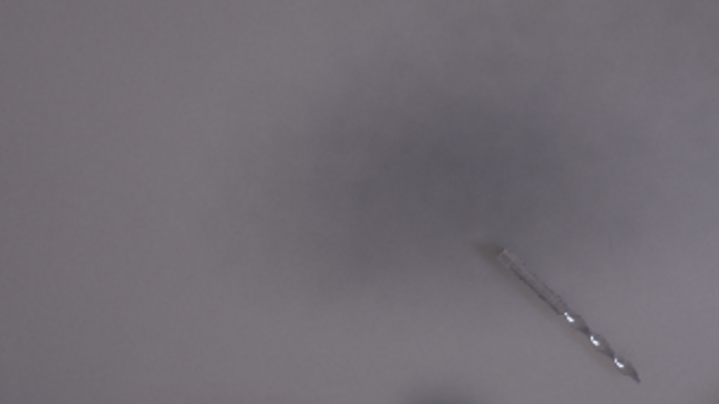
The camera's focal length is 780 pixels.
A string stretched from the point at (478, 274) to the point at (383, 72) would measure 0.065m.
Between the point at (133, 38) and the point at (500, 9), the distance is 0.101m.
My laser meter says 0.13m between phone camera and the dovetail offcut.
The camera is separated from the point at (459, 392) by 0.237m.
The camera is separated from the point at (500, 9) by 0.212m.
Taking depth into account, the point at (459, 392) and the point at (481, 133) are 0.081m apart.
